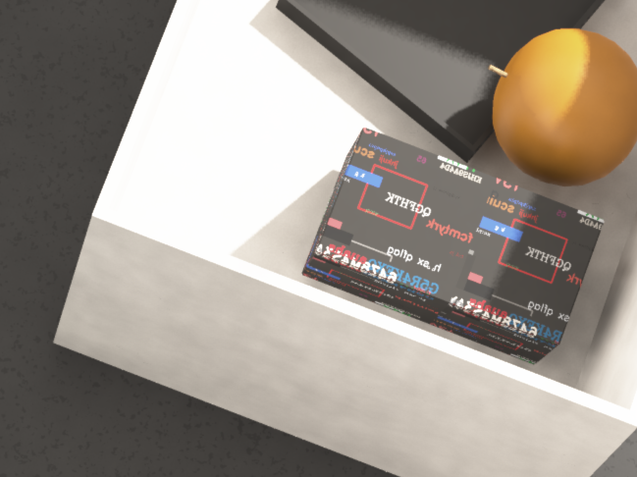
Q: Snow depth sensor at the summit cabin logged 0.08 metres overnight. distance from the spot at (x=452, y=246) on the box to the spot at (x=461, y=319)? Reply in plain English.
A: Straight line: 0.04 metres.
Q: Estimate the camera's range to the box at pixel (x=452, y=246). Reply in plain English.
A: About 1.82 metres.
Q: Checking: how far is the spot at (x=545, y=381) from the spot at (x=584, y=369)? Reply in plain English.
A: Estimated: 0.23 metres.
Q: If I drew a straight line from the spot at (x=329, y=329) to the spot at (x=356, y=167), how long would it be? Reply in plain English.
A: They're about 0.16 metres apart.
